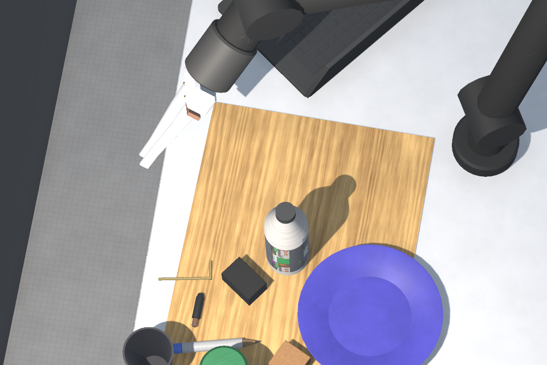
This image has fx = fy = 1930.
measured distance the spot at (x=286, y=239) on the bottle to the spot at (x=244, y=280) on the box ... 0.5 feet
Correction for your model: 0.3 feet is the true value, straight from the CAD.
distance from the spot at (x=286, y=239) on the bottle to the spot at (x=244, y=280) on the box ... 0.3 feet
